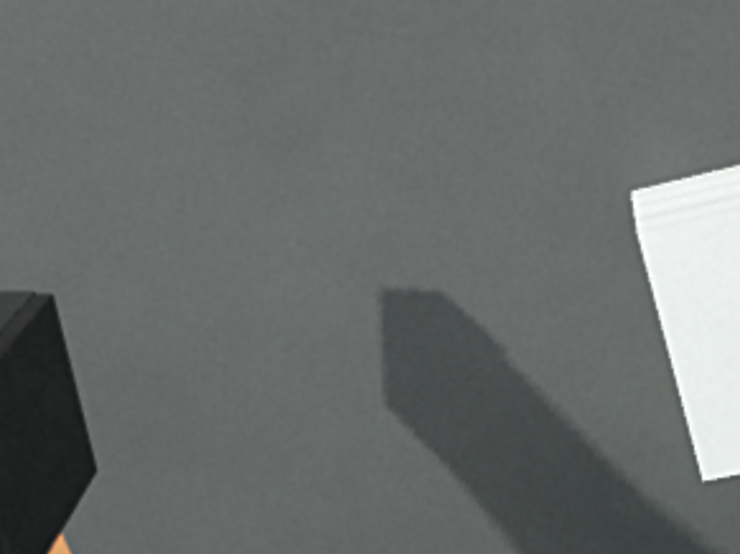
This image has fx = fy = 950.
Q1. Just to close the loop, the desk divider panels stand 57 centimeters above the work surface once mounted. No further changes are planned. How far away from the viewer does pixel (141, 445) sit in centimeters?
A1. 18.5 centimeters

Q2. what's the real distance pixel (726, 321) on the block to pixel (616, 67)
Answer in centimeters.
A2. 4.1 centimeters

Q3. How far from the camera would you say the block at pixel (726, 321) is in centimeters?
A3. 13.5 centimeters

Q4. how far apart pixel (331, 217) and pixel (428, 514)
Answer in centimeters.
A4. 6.3 centimeters

